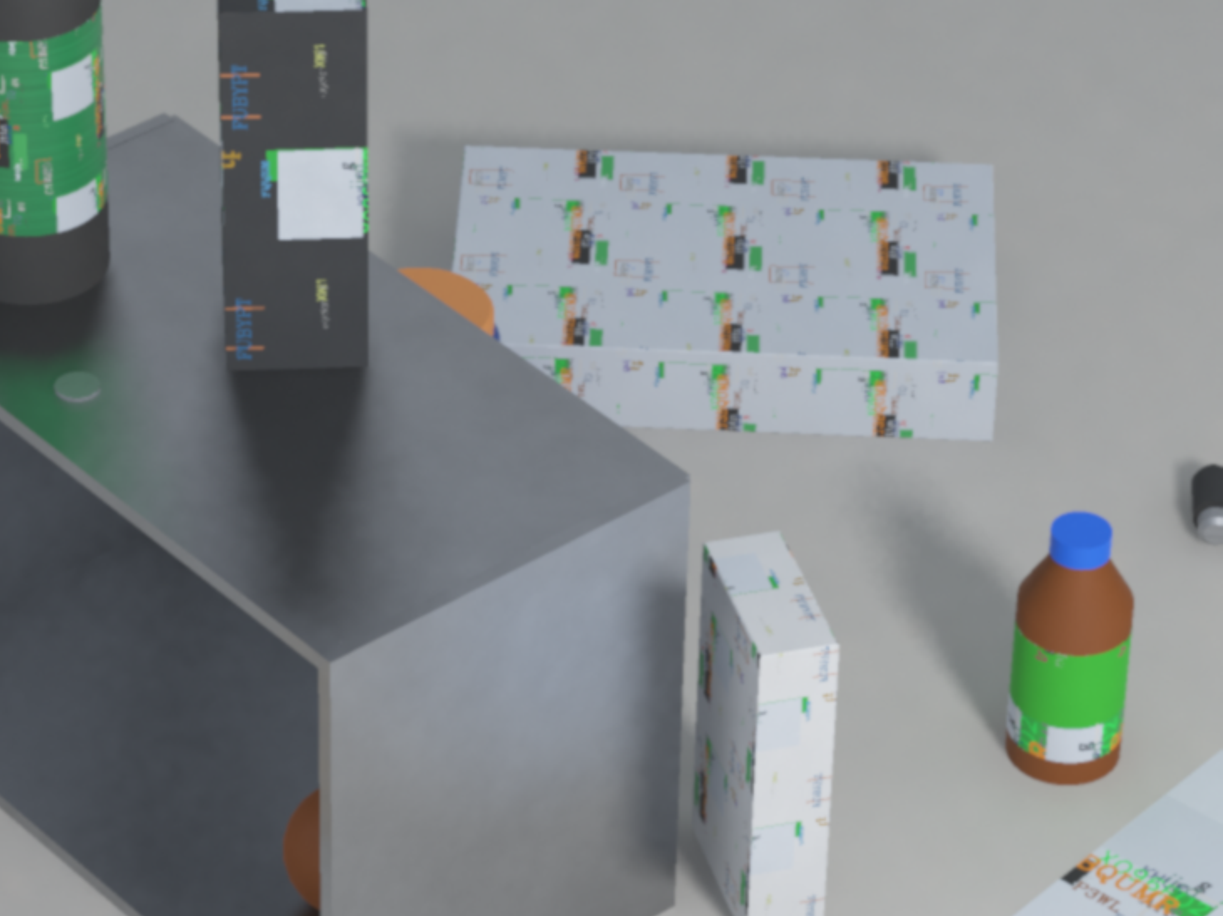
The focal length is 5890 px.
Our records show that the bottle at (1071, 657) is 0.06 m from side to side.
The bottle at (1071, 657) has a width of 0.06 m.
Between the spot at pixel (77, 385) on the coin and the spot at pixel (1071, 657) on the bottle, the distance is 0.56 m.
